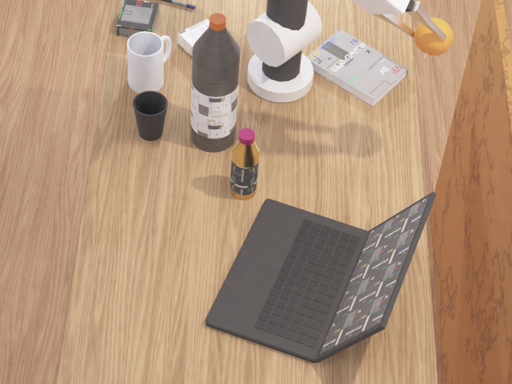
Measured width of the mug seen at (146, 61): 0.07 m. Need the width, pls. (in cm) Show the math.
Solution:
Physical size ≈ 7.0 cm (your figure)
There's nothing to calculate: the width is 7.0 cm.
